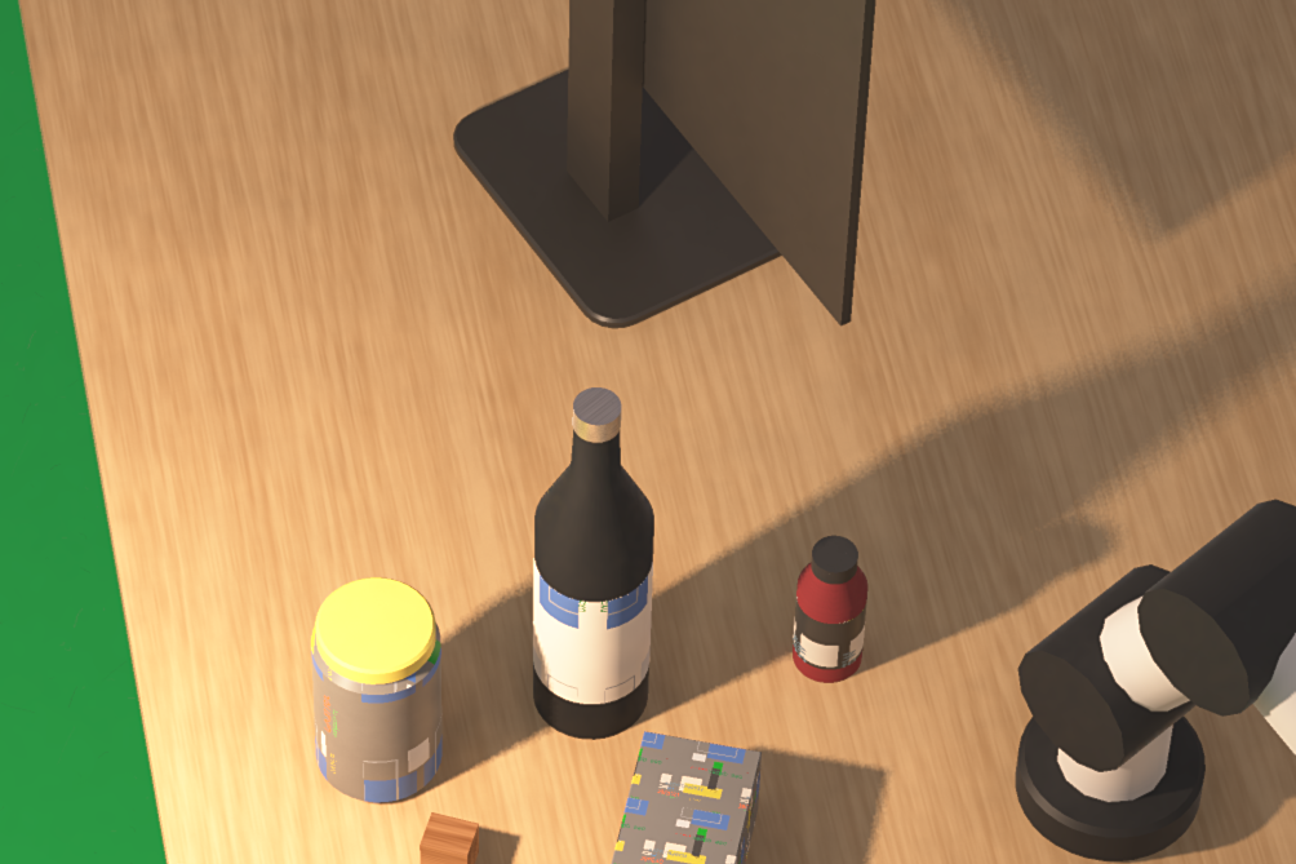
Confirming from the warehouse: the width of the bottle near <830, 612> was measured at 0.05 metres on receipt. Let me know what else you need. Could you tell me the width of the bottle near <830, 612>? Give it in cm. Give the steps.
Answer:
Physical size ~ 5.0 cm (as stated)
No estimate is needed, so the answer is 5.0 cm.
